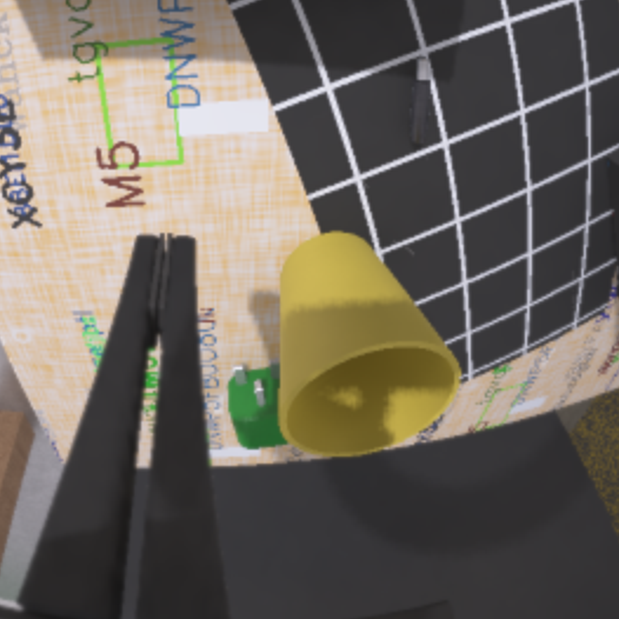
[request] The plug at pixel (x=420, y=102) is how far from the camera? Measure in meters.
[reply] about 0.201 m
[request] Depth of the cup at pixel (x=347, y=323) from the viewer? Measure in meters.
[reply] about 0.186 m
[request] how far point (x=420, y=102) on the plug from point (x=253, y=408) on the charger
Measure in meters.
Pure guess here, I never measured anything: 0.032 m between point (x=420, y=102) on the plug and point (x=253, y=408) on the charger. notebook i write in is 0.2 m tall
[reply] about 0.193 m
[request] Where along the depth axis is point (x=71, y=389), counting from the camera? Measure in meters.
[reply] about 0.299 m
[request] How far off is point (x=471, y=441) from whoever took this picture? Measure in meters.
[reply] about 0.78 m
